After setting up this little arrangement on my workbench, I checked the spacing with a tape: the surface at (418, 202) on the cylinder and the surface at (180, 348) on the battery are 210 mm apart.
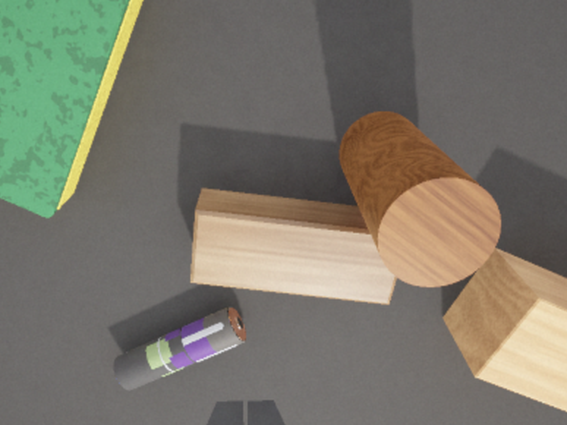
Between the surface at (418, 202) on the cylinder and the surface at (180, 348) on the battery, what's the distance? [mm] 210 mm
